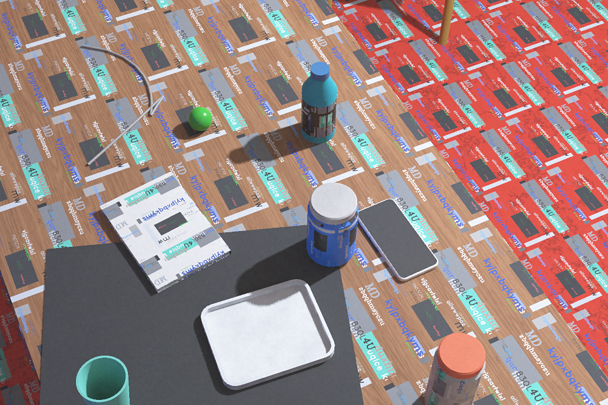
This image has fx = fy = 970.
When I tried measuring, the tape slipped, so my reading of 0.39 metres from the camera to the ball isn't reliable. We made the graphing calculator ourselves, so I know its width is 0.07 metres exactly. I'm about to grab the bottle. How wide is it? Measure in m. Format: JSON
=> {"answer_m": 0.05}
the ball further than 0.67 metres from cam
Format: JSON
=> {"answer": true}
